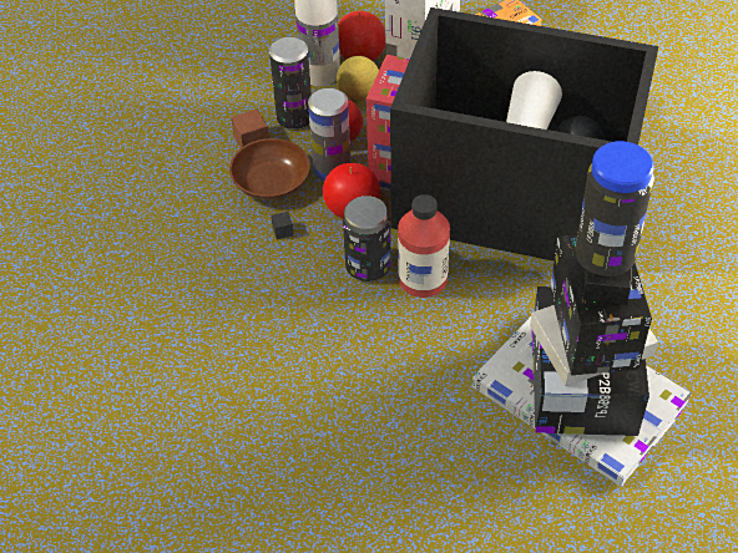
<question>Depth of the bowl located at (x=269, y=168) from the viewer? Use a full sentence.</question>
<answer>The bowl located at (x=269, y=168) is at a depth of 1.74 m.</answer>
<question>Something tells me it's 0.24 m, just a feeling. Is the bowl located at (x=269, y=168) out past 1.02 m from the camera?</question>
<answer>yes</answer>
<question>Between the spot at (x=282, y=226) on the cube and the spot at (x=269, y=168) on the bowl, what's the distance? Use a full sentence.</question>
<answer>From the spot at (x=282, y=226) on the cube to the spot at (x=269, y=168) on the bowl it is 0.13 m.</answer>
